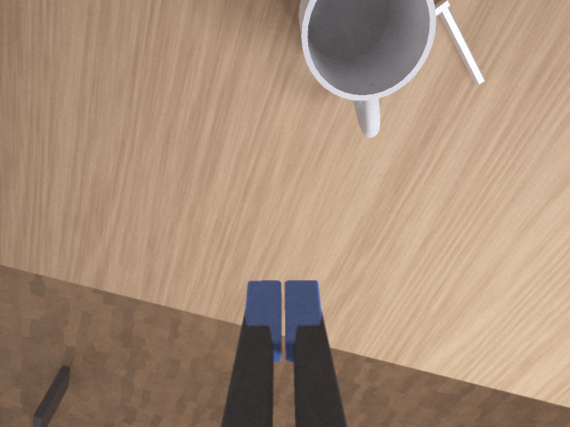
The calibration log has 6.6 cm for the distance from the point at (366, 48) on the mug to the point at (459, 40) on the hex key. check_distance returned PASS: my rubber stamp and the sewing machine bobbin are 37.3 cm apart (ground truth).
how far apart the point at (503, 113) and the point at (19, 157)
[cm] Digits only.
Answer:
41.2
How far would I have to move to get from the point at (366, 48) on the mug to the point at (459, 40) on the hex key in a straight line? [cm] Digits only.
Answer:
6.6
